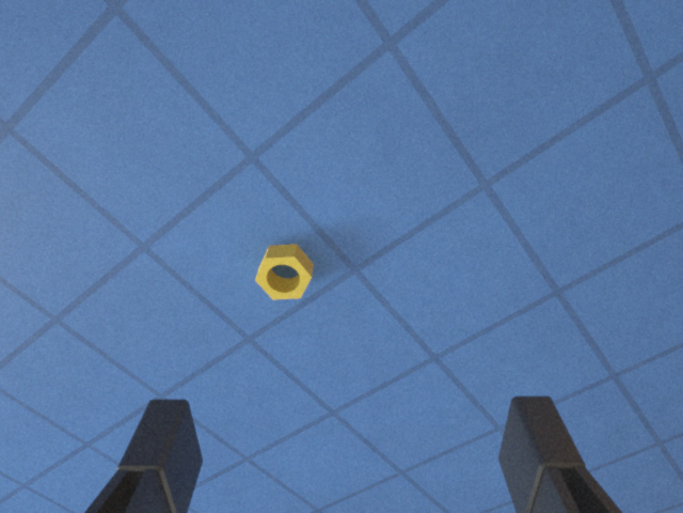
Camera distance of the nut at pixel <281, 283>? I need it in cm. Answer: 15.7
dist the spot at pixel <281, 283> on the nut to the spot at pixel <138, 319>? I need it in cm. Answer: 5.8
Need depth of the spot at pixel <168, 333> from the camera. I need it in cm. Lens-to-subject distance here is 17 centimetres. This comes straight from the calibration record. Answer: 17
